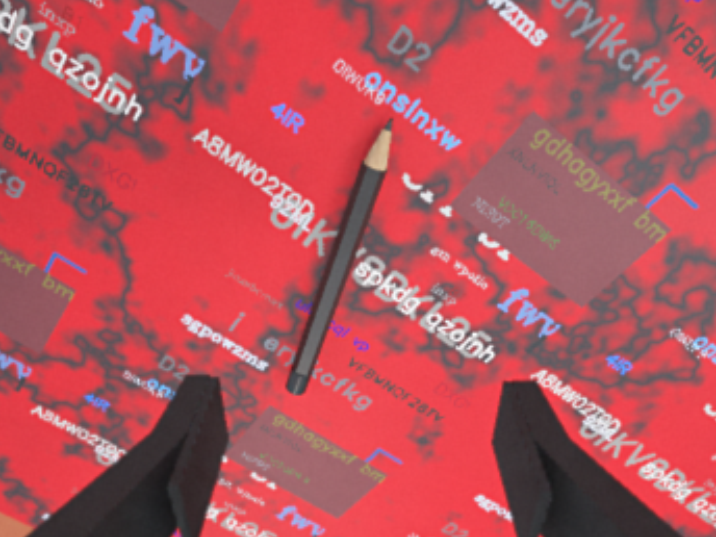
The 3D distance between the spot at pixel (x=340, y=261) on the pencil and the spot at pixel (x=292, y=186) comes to 35 millimetres.
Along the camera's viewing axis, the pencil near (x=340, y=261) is 205 millimetres out.
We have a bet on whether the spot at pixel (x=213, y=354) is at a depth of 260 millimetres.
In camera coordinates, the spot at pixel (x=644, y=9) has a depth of 166 millimetres.
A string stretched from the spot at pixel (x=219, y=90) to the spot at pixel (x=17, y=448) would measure 233 millimetres.
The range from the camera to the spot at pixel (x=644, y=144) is 186 millimetres.
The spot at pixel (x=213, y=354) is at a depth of 244 millimetres.
